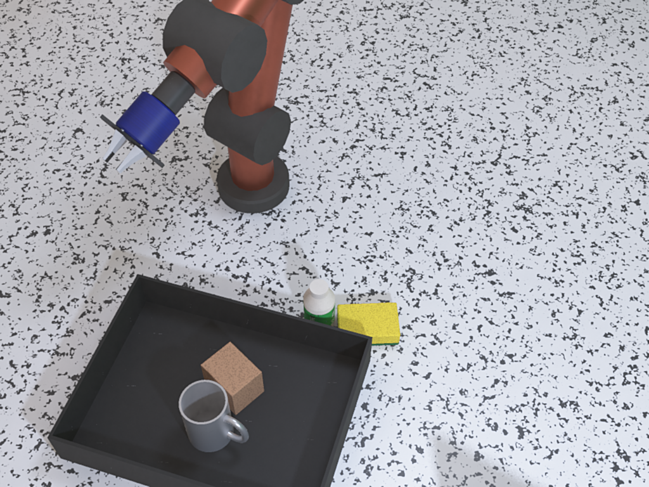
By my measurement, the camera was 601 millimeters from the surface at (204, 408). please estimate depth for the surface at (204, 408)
601 millimeters
